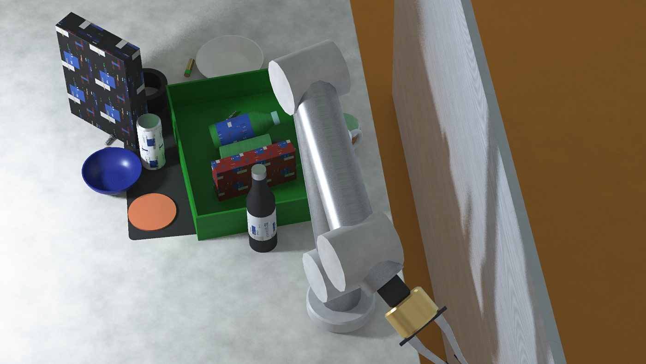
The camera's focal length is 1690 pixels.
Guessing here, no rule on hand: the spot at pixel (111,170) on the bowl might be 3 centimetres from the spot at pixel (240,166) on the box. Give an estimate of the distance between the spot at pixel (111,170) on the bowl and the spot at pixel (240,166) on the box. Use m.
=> 0.31 metres
